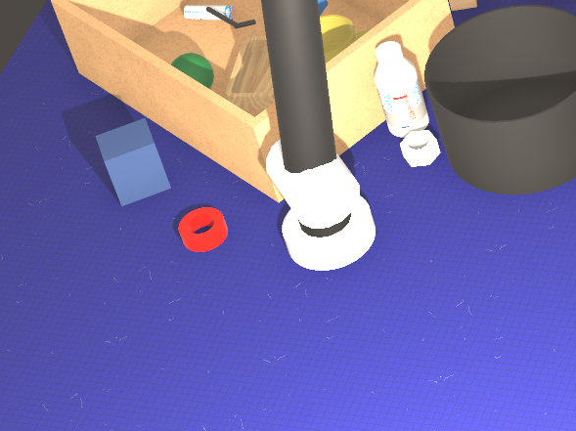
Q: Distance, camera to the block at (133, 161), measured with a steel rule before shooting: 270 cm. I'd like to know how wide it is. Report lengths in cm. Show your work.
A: Depth ≈ 270.0 cm (as stated)
Endpoints: (107, 171), (158, 152)
Size in the image = sqrt((158 - 107)^2 + (171 - 152)^2) = 54 px
Focal length ≈ 2650 px
Physical size = depth * size in the image / focal length = 270.0 * 54 / 2650 = 5.5 cm
